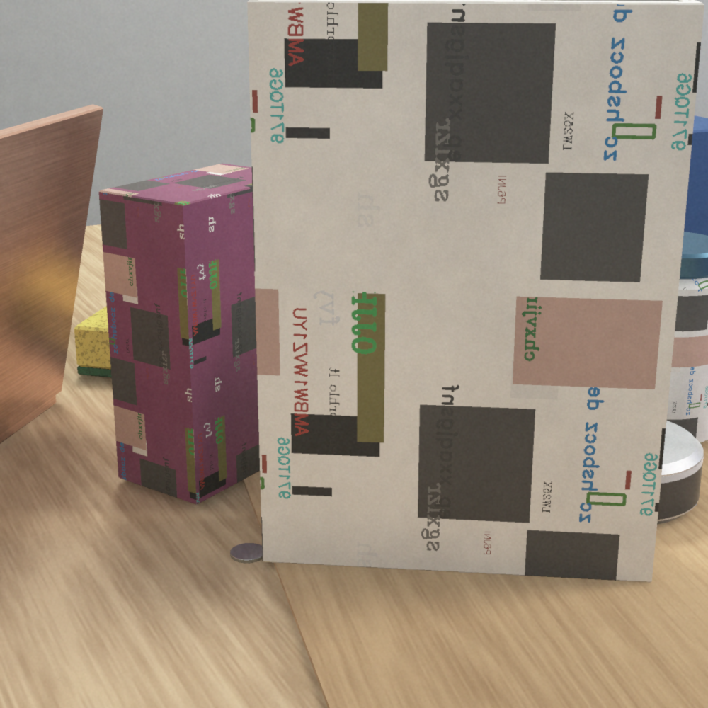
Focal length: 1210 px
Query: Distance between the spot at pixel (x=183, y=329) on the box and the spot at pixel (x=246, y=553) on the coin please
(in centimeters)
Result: 12.2 centimeters
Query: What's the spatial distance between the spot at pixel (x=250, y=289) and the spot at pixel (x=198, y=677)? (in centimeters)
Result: 23.3 centimeters
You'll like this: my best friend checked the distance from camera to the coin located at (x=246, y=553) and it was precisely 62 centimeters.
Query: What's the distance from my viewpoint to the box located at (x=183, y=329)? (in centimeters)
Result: 63.9 centimeters
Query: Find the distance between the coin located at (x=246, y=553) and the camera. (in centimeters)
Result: 62 centimeters
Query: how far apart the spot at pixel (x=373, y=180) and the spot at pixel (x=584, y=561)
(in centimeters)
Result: 21.2 centimeters
